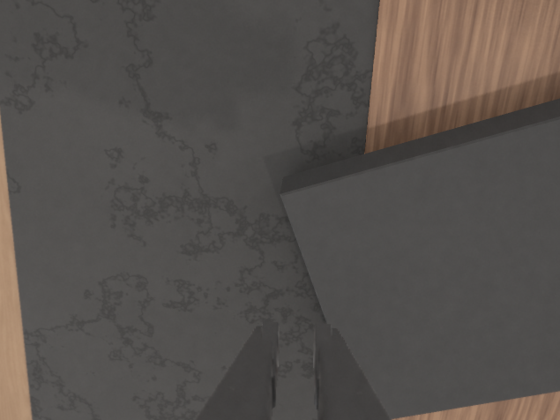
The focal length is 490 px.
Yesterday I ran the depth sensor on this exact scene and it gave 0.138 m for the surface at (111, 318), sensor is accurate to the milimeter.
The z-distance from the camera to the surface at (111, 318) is 0.138 m.
